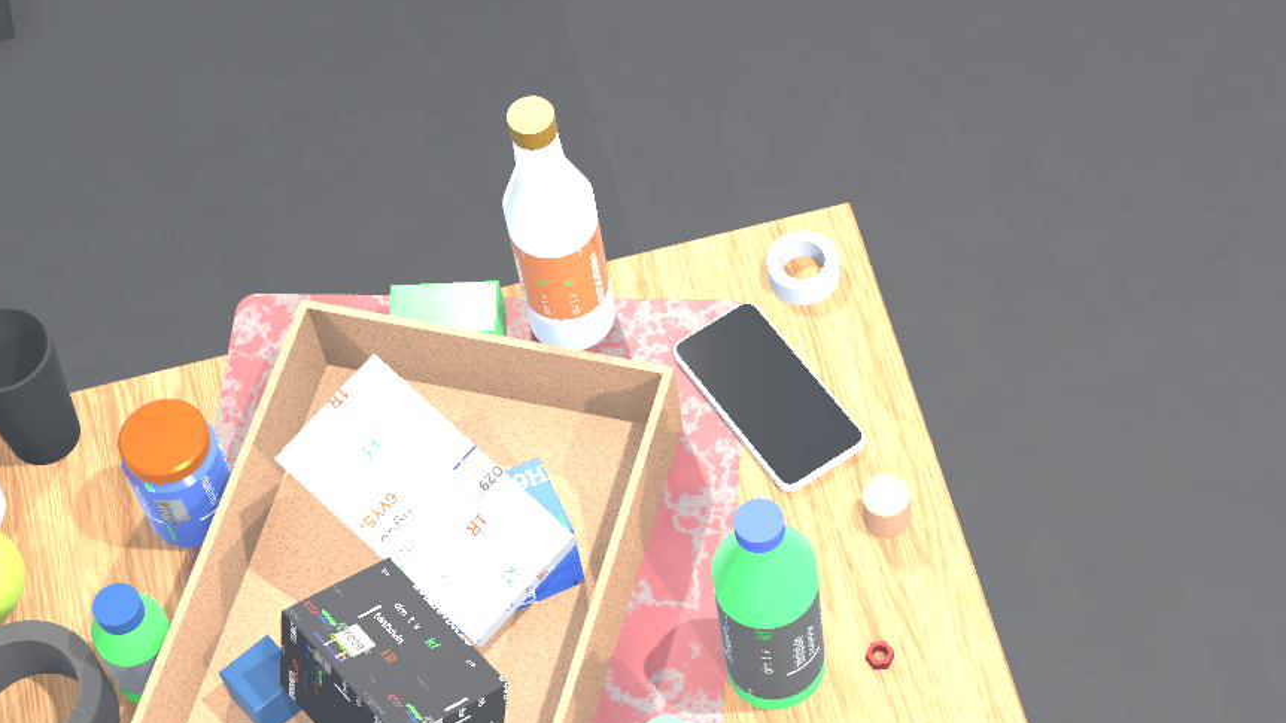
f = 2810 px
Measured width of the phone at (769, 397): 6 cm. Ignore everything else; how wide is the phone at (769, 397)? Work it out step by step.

Physical span = 6.0 cm, as given
There's nothing to calculate: the width is 6.0 cm.
